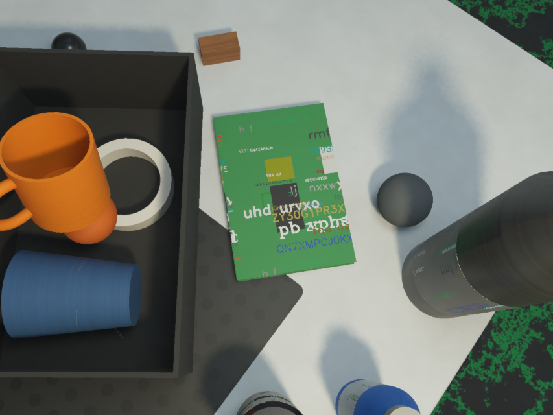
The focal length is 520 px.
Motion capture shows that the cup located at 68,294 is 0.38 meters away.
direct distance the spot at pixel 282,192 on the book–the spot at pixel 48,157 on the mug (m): 0.195
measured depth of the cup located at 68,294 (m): 0.38
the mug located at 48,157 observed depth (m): 0.396
